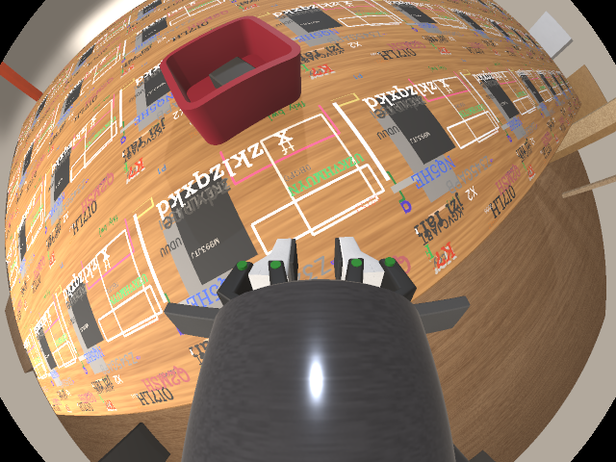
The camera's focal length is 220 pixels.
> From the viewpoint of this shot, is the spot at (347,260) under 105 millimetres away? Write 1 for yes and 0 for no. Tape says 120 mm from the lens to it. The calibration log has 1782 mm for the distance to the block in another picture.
0
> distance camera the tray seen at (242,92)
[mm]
It's 148 millimetres away.
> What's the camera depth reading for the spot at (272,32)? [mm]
The depth is 146 millimetres.
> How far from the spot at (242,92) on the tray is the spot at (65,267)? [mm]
Straight line: 343 millimetres.
